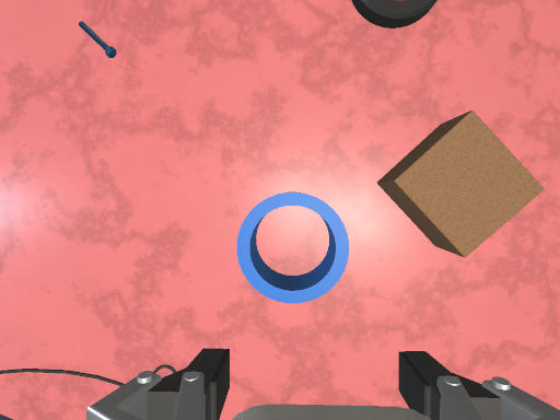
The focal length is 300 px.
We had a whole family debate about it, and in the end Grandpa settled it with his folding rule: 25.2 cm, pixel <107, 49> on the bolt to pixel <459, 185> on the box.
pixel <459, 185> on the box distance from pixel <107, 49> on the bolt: 25.2 cm
